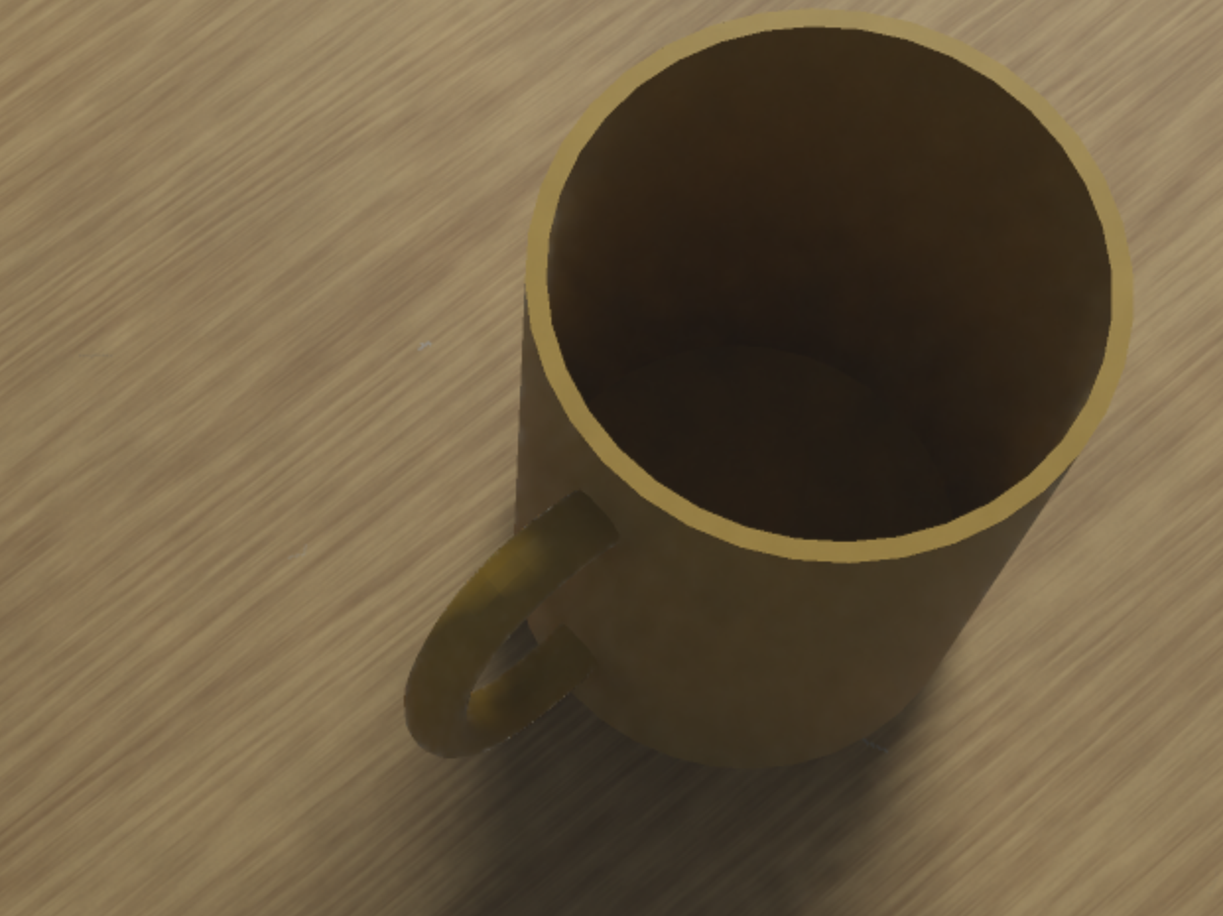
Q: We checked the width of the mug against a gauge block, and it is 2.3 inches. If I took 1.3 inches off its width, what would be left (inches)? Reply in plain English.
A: That comes to 1 inch.
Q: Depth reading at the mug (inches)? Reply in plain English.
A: The depth of the mug is 13.2 inches.
